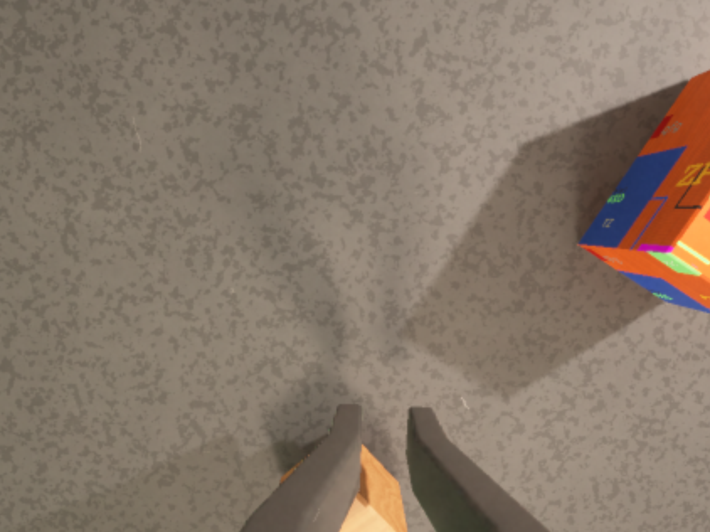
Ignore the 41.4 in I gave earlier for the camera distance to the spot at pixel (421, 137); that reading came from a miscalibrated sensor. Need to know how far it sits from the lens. 6.6 in
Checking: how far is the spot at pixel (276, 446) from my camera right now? 7.2 in
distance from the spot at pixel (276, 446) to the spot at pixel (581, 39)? 8.8 in
